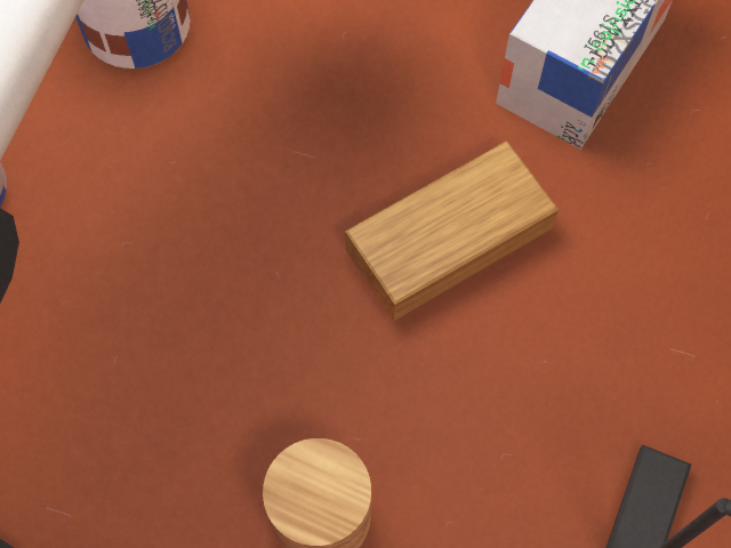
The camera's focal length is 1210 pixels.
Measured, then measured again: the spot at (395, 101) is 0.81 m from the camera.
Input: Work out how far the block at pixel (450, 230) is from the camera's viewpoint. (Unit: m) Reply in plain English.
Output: The depth is 0.739 m.
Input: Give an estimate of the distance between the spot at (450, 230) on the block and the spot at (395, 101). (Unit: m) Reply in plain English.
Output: It comes to 0.118 m.
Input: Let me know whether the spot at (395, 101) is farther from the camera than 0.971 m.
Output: no
